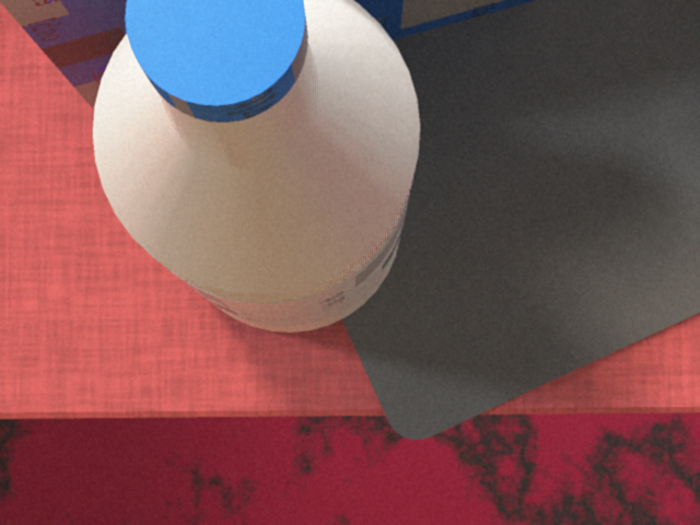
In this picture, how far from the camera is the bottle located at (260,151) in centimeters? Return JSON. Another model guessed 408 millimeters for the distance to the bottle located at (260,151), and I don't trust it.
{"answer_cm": 34.2}
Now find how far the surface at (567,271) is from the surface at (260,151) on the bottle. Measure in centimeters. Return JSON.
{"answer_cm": 26.5}
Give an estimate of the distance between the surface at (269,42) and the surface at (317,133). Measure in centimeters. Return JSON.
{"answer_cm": 6.8}
